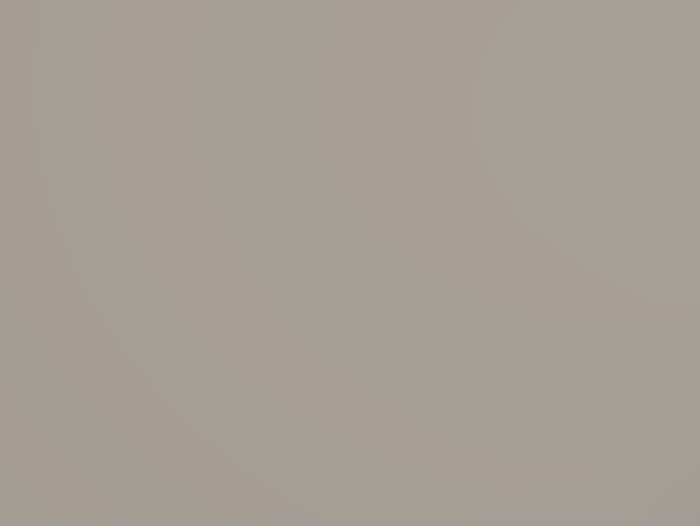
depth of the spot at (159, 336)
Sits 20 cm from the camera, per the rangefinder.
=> 20 cm.
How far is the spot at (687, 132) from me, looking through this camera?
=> 20.4 cm from the camera.
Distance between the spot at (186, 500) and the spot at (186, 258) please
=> Straight line: 3.4 cm.
